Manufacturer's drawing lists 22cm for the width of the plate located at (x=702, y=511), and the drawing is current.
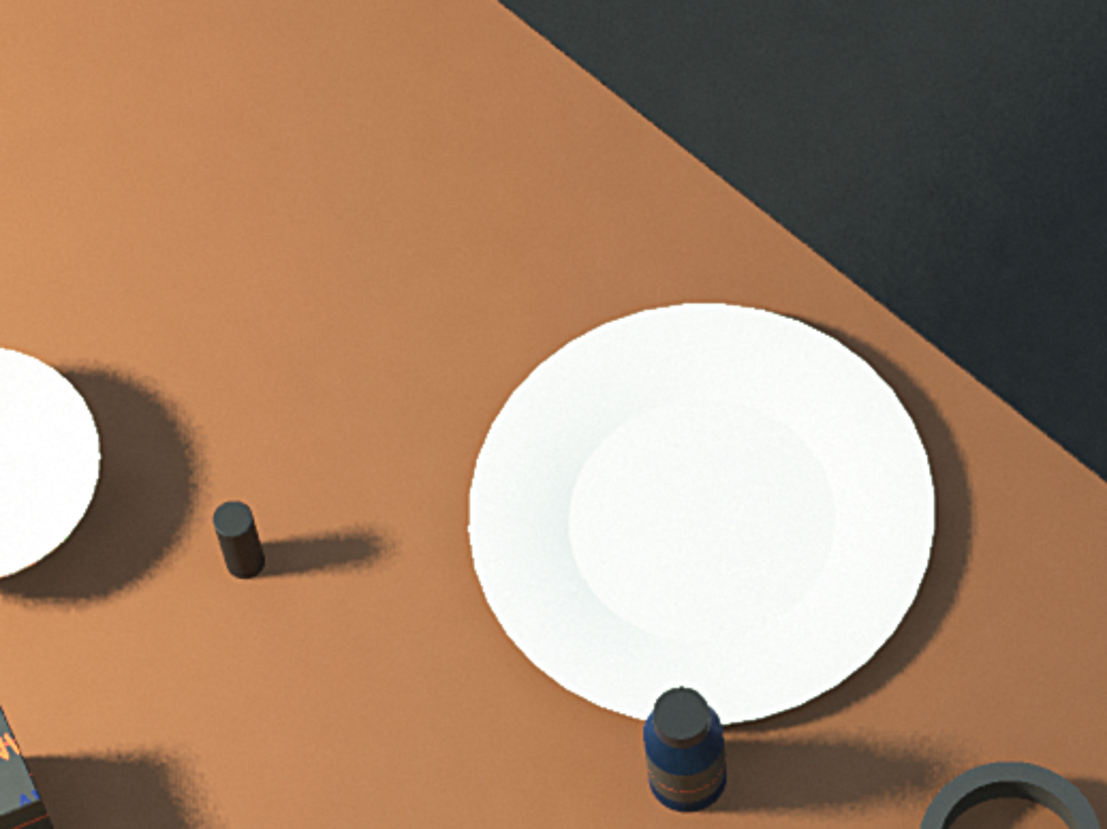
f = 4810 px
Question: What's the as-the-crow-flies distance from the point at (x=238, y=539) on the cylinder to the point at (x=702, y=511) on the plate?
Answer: About 22cm.

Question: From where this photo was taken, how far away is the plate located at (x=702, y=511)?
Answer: About 230cm.

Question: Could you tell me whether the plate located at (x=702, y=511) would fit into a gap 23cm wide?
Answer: Yes.

